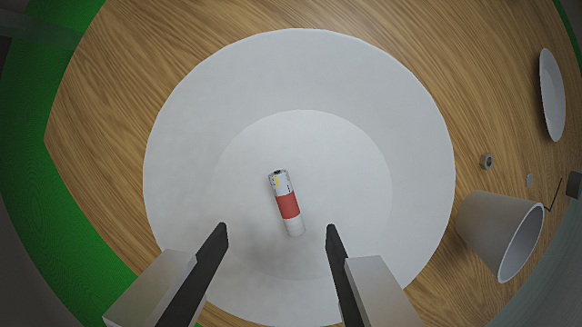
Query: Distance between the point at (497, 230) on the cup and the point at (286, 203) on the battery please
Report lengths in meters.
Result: In the real scene, the point at (497, 230) on the cup and the point at (286, 203) on the battery are separated by 0.176 meters, point to point.
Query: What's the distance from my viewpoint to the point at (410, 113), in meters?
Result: The point at (410, 113) sits 0.135 meters from the camera.
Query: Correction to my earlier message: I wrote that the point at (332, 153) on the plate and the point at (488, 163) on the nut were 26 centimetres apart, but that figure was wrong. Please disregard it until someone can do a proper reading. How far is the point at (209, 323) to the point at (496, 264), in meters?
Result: A string stretched from the point at (209, 323) to the point at (496, 264) would measure 0.31 meters.
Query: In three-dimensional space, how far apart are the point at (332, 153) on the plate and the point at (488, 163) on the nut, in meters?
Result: The point at (332, 153) on the plate and the point at (488, 163) on the nut are 0.179 meters apart.
